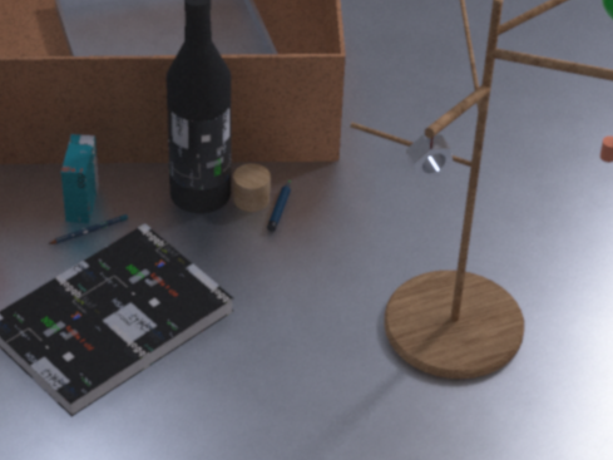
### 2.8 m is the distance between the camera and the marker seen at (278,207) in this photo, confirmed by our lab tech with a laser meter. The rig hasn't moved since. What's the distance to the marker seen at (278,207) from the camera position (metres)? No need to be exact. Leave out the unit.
2.8

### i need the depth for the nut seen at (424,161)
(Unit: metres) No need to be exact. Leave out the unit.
2.2

